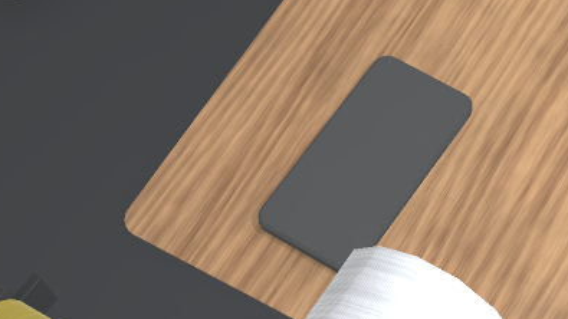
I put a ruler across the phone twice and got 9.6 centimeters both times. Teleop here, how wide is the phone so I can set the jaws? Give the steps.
Actual size = 9.6 cm (your figure)
Answer: 9.6 cm
